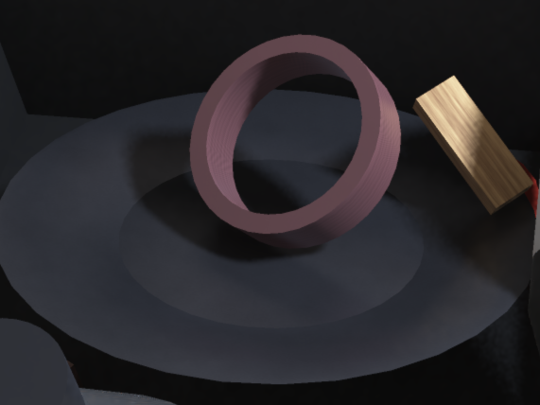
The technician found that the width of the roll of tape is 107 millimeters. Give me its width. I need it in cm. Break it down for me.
Real span ≈ 10.7 cm (as stated)
There's nothing to calculate: the width is 10.7 cm.
